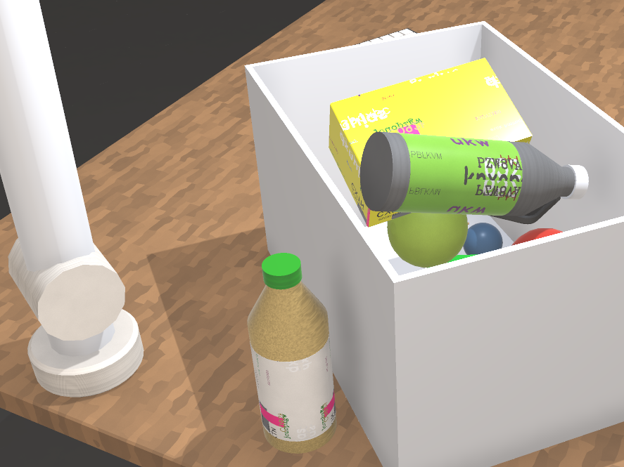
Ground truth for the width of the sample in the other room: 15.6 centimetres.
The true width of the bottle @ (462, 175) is 6.1 centimetres.
